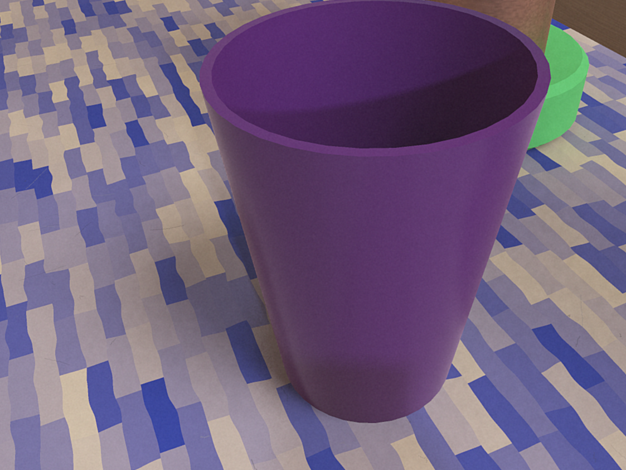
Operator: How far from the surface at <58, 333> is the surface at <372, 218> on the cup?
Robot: 6.3 inches.
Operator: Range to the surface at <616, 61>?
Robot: 15.9 inches.
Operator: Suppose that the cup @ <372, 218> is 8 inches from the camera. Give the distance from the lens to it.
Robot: 8 inches.
